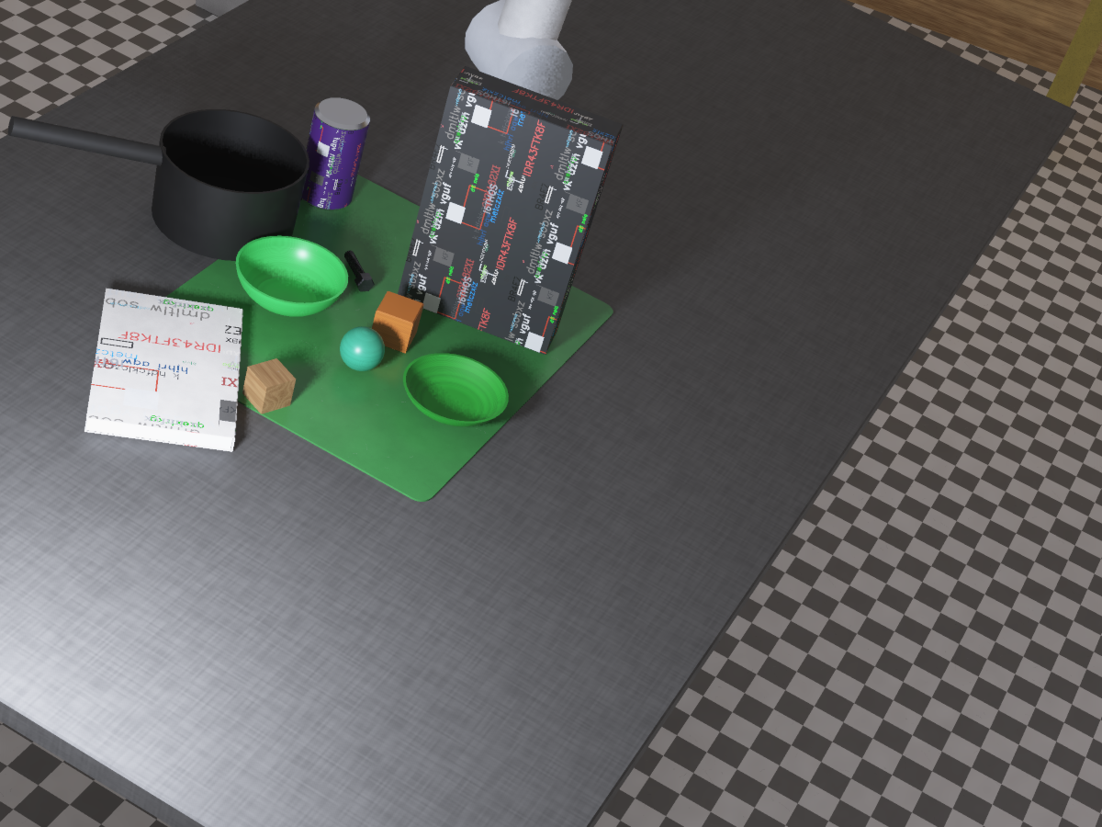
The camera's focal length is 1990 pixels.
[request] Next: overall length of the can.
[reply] 0.13 m.
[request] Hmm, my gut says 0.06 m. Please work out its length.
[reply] 0.13 m.
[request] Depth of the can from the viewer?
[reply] 2.33 m.
